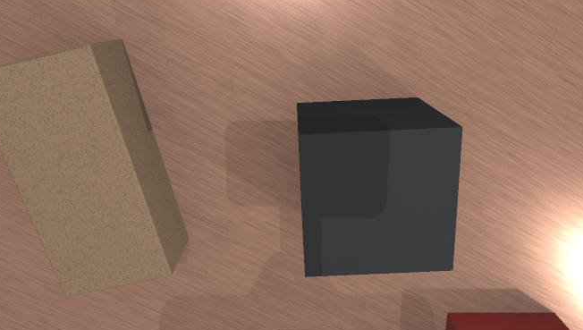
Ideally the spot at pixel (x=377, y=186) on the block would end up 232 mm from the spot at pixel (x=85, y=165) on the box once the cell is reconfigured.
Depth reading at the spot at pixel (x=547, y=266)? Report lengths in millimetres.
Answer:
I'd say 249 mm.
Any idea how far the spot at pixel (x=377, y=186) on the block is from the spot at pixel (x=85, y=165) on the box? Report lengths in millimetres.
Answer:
Looks like 124 mm.
